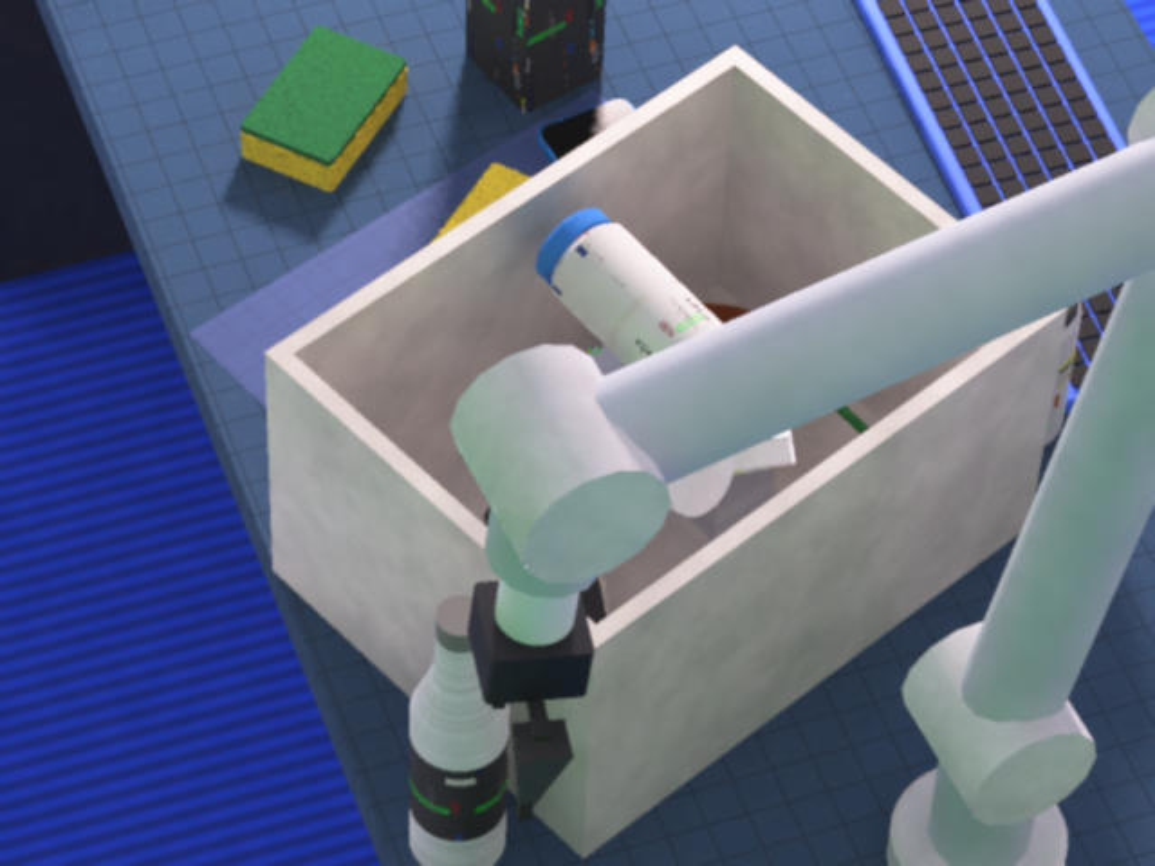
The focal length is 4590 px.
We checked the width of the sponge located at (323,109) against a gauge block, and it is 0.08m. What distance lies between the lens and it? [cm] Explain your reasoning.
Real size = 8.0 cm (given)
Edges: (278, 74), (369, 141)
Apparent size = sqrt((369 - 278)^2 + (141 - 74)^2) = 113 px
Distance = focal length * real size / apparent size = 4590 * 8.0 / 113 = 325.0 cm
